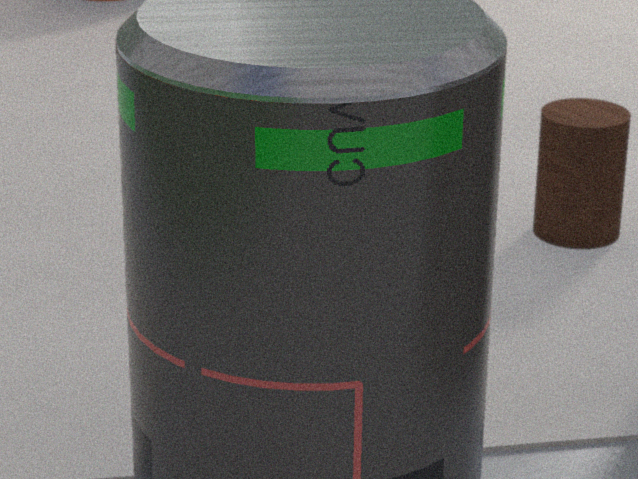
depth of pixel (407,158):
0.303 metres
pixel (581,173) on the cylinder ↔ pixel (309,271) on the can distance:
0.199 metres
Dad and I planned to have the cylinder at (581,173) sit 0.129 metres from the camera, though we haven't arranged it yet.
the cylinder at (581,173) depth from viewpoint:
0.489 metres
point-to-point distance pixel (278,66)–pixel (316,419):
0.068 metres
